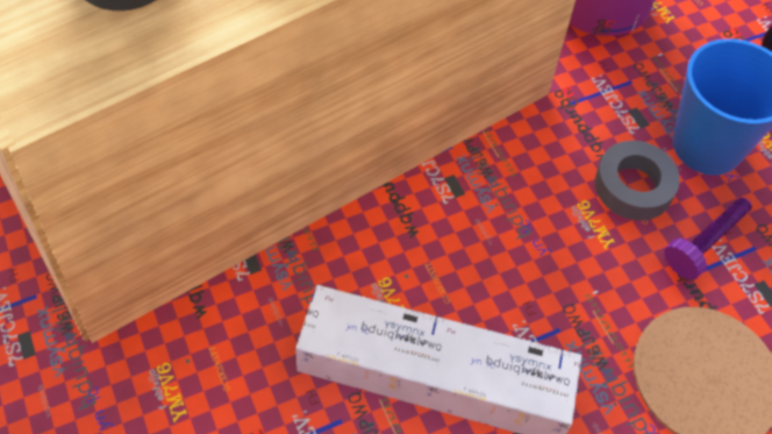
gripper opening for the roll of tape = 57 mm
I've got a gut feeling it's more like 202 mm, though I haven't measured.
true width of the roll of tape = 57 mm
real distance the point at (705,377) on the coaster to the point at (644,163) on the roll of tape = 162 mm
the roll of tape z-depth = 786 mm
